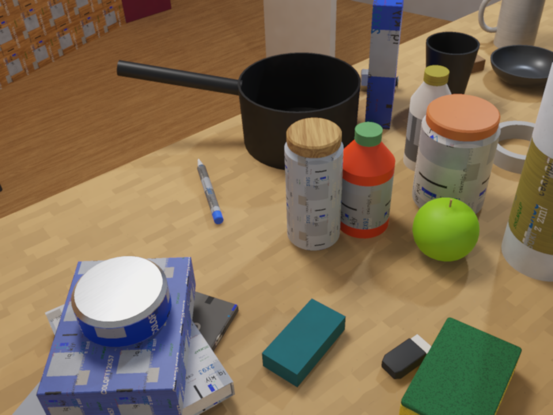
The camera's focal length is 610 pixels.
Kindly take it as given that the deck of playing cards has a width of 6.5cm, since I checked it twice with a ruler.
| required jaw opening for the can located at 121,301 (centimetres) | 8 |
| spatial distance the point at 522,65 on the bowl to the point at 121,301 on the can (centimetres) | 82 |
